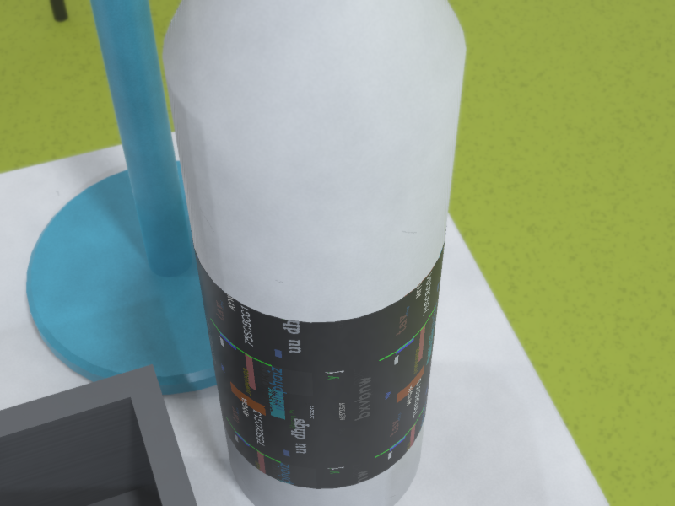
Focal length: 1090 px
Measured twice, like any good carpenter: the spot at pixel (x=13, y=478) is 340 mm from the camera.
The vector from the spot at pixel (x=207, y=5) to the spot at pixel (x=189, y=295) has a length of 202 mm.
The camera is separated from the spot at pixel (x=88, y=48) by 1635 mm.
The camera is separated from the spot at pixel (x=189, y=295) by 413 mm.
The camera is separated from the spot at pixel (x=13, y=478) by 340 mm.
